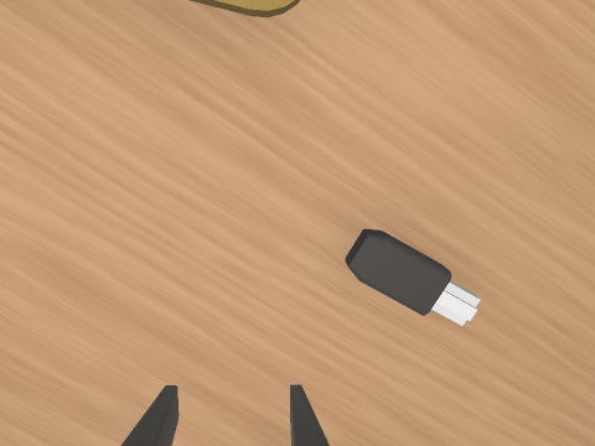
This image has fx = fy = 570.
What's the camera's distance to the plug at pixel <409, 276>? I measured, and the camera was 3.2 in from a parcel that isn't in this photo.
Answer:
7.8 in.
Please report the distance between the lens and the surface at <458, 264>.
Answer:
8.4 in.
